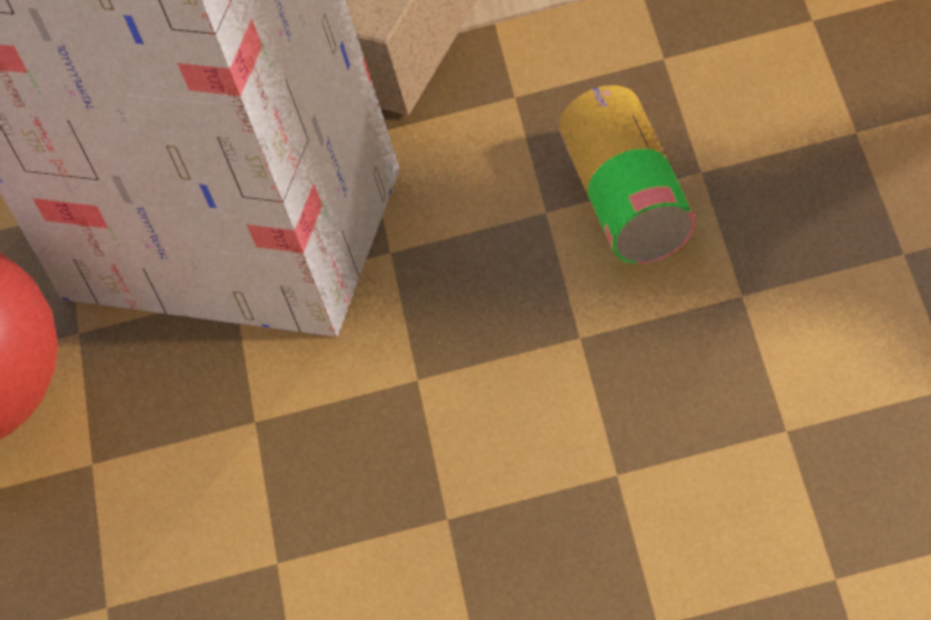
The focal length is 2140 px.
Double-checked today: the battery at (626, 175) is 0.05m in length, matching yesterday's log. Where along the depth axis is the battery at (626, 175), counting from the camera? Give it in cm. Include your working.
True size = 5.0 cm (given)
Endpoints: (586, 93), (665, 257)
Size in pixels = sqrt((665 - 586)^2 + (257 - 93)^2) = 182 px
Distance = focal length * true size / size in pixels = 2140 * 5.0 / 182 = 58.8 cm
